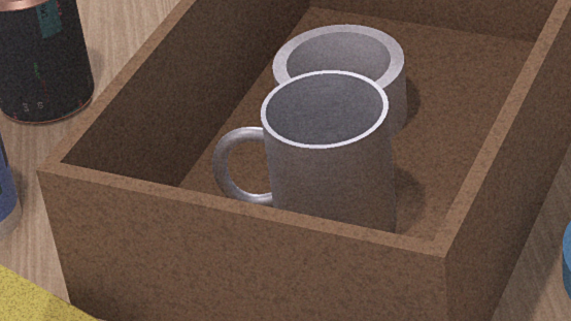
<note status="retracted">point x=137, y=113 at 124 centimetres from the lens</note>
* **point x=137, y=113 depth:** 100.7 centimetres
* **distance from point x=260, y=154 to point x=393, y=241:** 27.6 centimetres
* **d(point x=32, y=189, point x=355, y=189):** 26.2 centimetres
